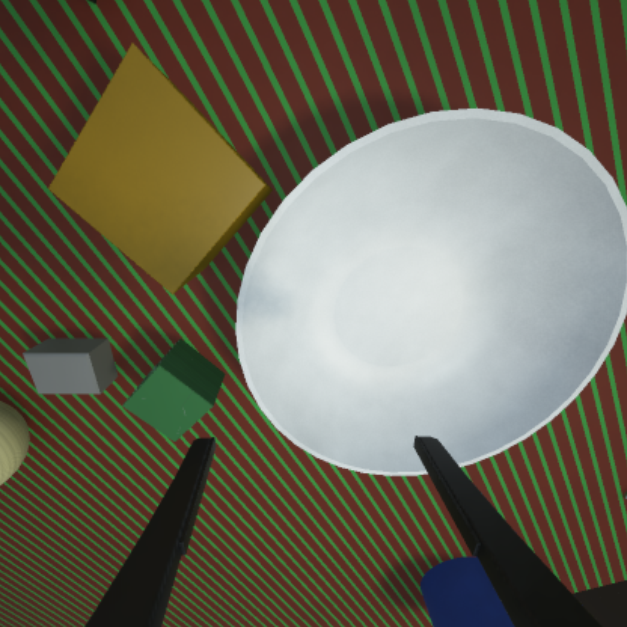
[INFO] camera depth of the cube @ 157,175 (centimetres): 11.5
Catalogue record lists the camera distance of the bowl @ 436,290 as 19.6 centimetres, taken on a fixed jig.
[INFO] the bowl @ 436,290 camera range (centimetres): 19.6
